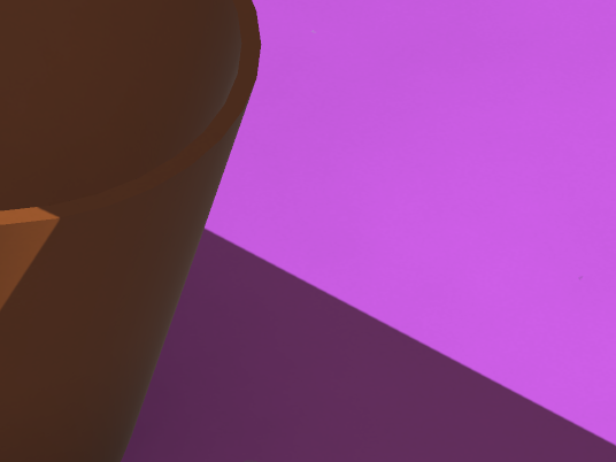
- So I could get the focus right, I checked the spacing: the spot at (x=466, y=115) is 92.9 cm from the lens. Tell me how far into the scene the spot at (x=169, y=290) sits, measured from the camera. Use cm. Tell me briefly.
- The depth is 81.9 centimeters.
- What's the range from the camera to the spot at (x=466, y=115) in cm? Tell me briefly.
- That's 92.9 centimeters.
